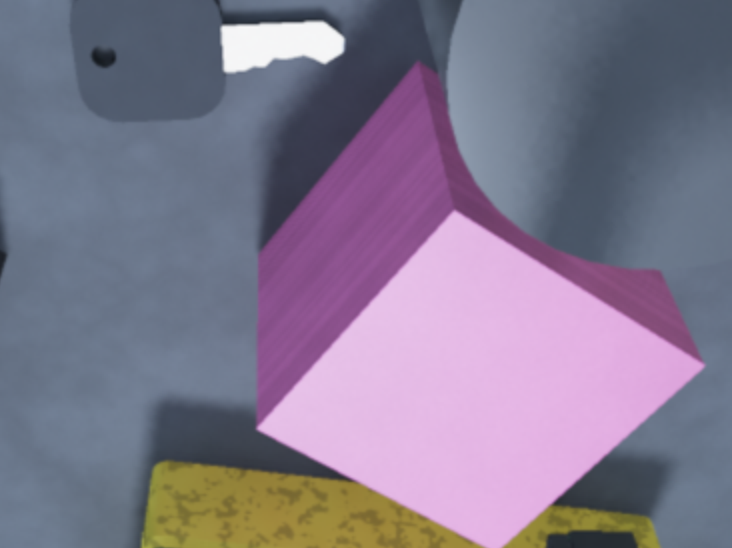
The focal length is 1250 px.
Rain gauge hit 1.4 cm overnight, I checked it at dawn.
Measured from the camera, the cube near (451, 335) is 17.8 cm away.
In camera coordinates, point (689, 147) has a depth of 12.3 cm.
